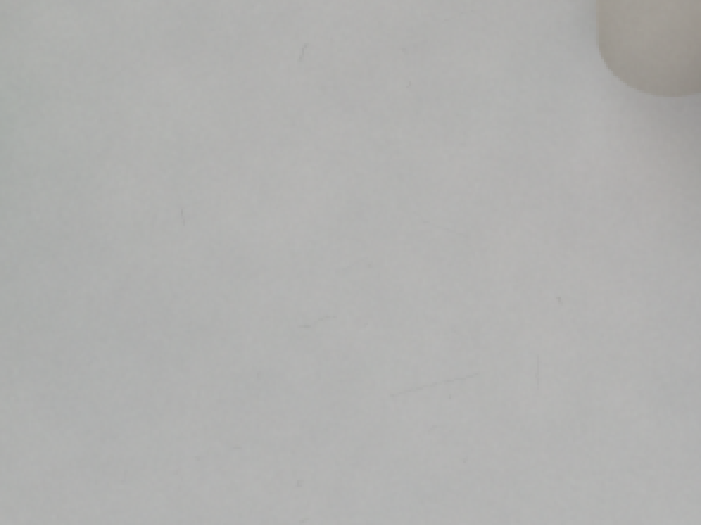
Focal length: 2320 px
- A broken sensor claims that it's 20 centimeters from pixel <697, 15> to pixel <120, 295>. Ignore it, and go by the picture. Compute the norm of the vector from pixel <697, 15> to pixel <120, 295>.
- 27.1 centimeters
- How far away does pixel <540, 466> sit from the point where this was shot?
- 94.2 centimeters
